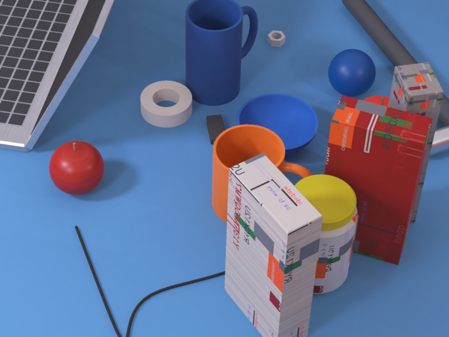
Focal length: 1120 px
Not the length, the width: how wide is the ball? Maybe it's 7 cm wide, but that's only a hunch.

5.5 cm

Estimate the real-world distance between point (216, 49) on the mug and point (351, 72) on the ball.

16.5 cm

